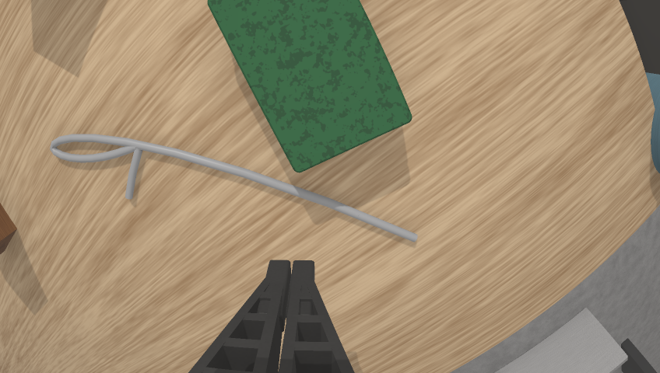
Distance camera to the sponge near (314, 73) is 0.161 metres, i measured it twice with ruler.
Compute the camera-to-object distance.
0.161 metres.

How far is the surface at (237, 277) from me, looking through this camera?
0.24 metres.

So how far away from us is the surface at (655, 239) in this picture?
1.223 metres.

